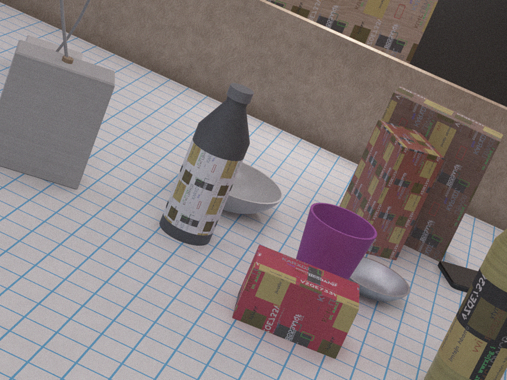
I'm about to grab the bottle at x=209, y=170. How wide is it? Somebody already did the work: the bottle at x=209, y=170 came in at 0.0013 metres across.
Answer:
Roughly 0.07 metres. The 0.0013 metres figure must have the wrong number or unit.
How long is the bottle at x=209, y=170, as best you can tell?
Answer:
I'd put the bottle at x=209, y=170 at 0.2 metres.
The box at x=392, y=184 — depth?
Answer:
Somewhere near 1.61 metres.
